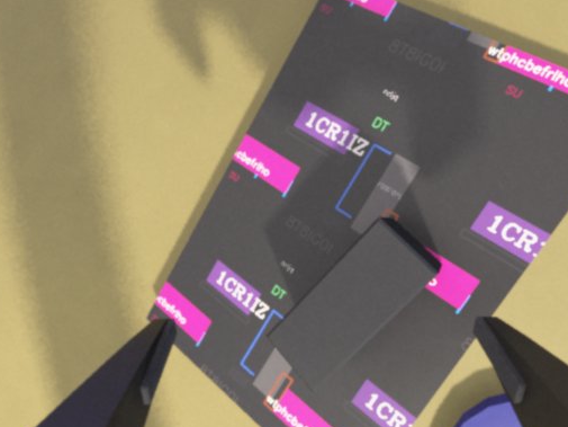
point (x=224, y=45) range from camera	10 in.
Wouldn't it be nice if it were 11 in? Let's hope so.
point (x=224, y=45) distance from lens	10 in.
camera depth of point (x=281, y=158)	8 in.
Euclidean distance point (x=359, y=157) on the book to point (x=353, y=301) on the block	3 in.
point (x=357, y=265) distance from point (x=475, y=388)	4 in.
